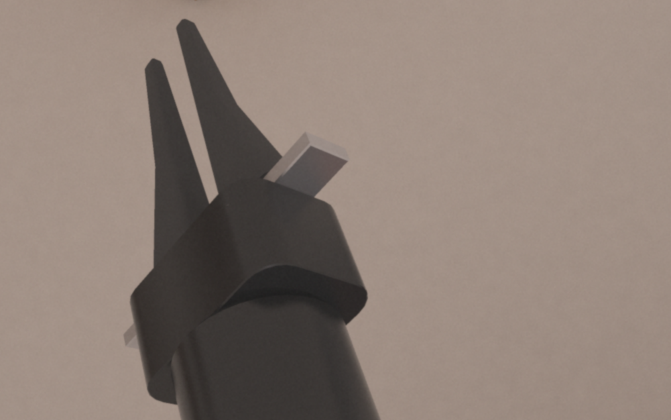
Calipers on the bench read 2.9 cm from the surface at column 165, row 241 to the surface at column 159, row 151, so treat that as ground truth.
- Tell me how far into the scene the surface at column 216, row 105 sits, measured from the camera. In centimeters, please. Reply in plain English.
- The camera is 24.9 cm from the surface at column 216, row 105.
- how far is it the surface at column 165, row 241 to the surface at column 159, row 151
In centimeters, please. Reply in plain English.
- That's given as 2.9 cm.
